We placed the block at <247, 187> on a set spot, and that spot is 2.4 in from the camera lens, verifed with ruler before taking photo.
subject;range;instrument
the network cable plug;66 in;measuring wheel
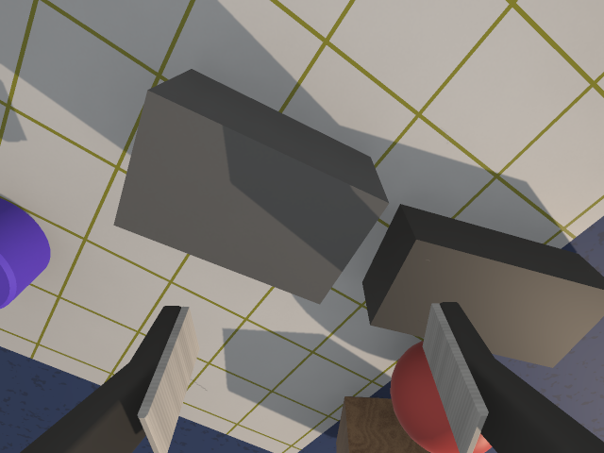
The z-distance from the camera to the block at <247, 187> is 2.4 in.
